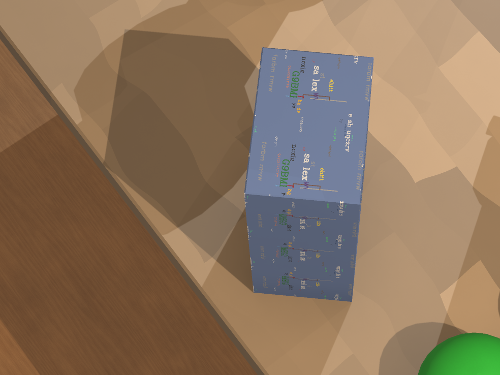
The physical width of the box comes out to 65 millimetres.
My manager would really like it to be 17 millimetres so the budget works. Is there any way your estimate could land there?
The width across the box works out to 65 millimetres.
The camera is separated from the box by 944 millimetres.
